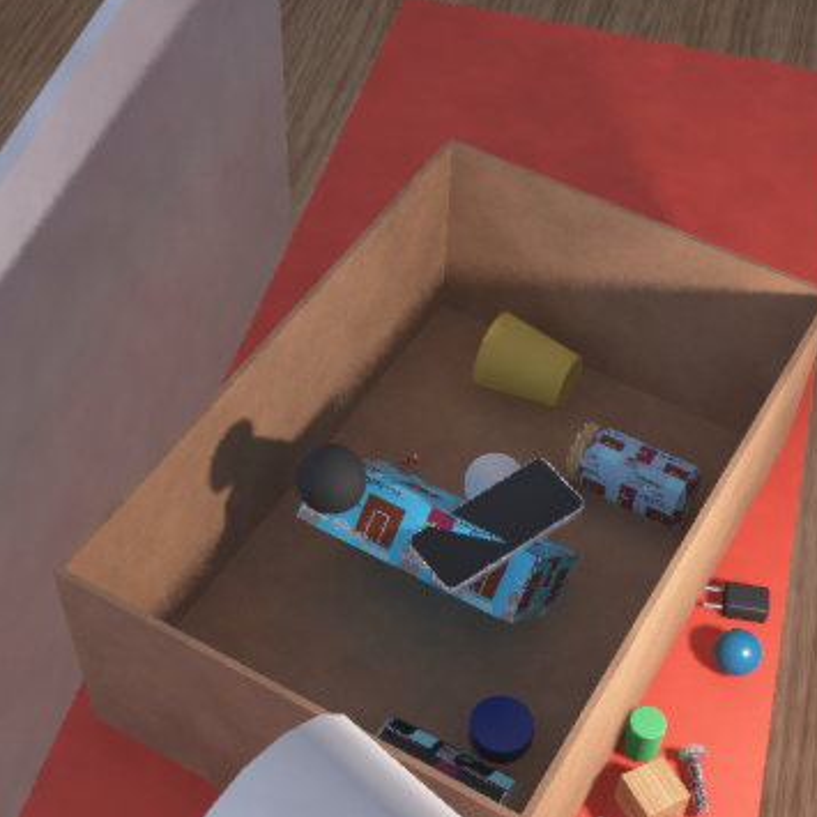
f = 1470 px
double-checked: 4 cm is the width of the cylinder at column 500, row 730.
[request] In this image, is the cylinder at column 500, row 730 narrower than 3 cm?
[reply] no
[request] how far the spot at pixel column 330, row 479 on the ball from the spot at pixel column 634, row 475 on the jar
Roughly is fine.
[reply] approx. 25 cm
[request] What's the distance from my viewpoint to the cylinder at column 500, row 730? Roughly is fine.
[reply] approx. 94 cm
